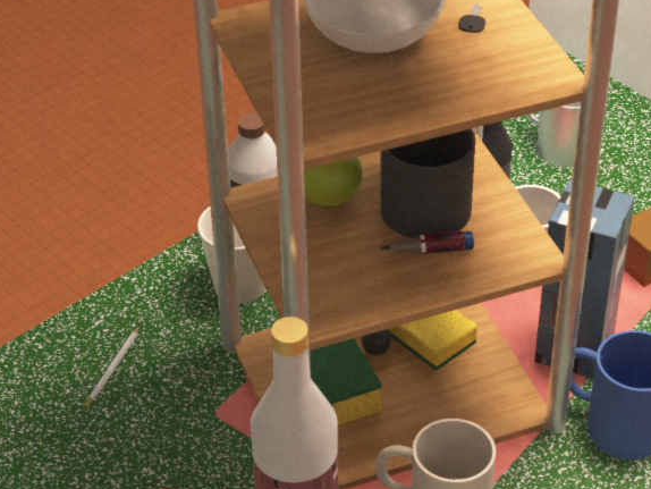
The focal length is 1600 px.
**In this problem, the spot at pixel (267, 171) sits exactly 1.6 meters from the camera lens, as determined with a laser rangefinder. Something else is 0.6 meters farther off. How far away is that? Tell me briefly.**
That would be 2.2 meters.

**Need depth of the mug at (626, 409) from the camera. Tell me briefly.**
The depth is 1.41 meters.

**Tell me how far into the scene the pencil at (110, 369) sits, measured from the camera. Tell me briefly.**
The camera is 1.53 meters from the pencil at (110, 369).

